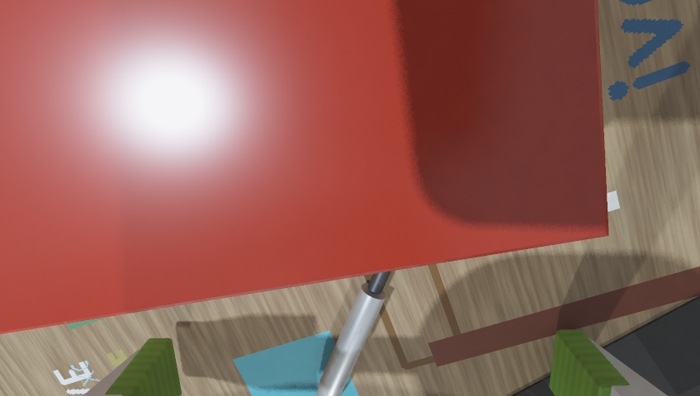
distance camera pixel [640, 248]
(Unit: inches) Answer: Pixel [640, 248] sits about 4 inches away.
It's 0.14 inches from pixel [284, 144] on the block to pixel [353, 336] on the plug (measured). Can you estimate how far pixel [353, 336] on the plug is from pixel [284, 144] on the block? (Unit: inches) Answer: I think there's been a mix-up: it looks like 3.3 inches, not 0.14 inches.
